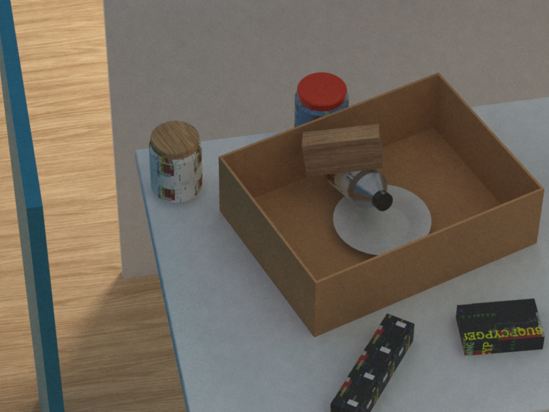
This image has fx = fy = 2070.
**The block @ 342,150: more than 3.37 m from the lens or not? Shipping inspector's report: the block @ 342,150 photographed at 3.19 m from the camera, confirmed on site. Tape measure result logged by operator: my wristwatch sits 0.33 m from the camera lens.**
No

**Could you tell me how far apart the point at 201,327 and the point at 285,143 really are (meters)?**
0.34 m

